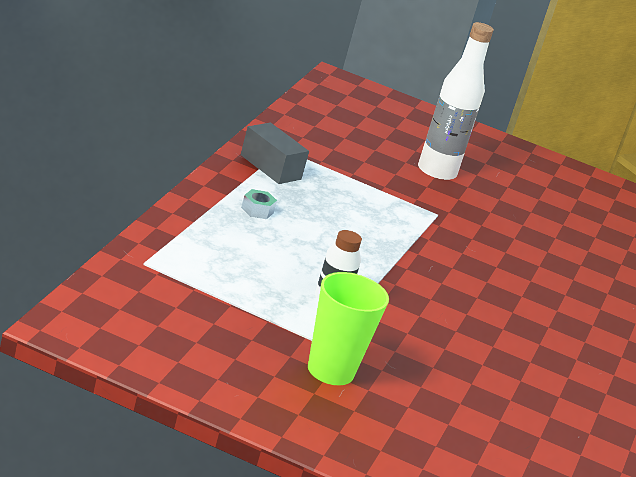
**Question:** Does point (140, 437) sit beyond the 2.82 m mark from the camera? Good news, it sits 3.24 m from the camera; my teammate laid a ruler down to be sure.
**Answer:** Yep.

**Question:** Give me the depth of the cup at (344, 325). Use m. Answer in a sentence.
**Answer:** The distance from the camera to the cup at (344, 325) is 2.14 m.

